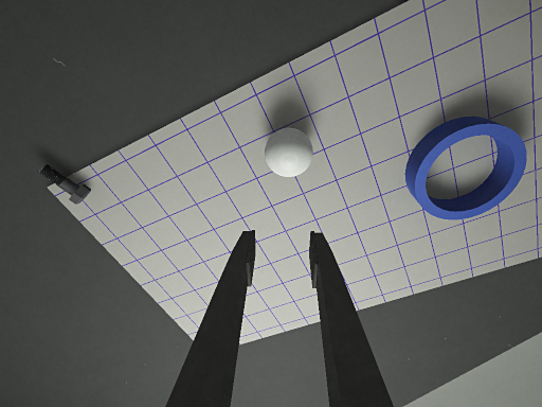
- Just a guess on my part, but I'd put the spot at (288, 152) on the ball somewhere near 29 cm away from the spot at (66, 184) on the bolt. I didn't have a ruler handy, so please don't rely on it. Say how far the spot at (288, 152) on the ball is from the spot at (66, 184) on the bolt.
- 22.2 cm
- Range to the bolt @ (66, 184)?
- The depth is 29.1 cm.
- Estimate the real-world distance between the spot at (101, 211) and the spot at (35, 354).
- 32.1 cm or so.
